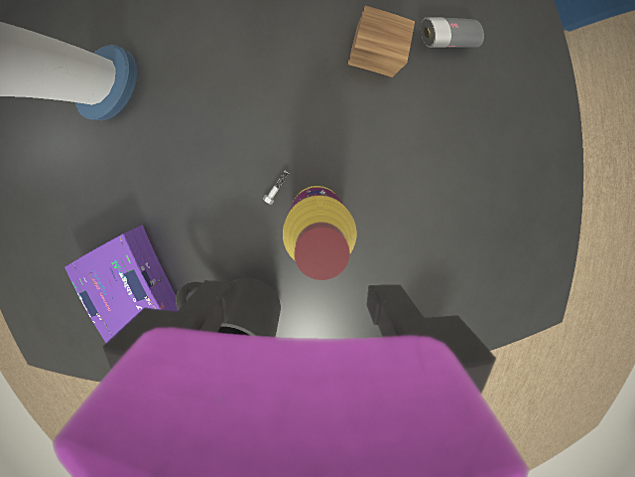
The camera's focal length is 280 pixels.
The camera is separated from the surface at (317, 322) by 31.1 cm.
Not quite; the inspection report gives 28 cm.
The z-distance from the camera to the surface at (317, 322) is 28 cm.
